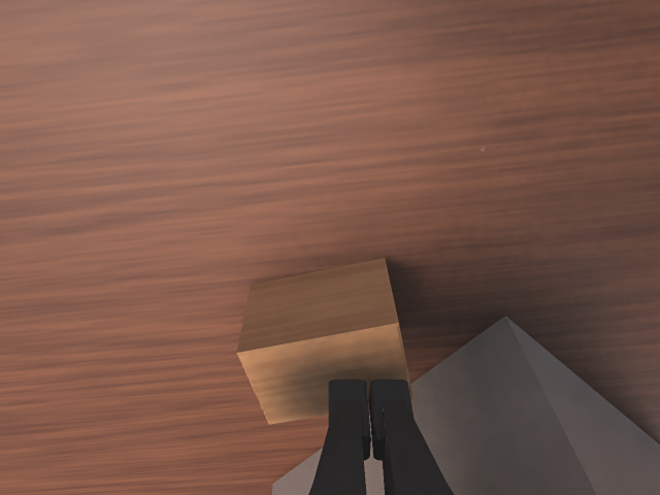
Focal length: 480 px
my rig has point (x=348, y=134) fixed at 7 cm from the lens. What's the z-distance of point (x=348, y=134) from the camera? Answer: 7 cm
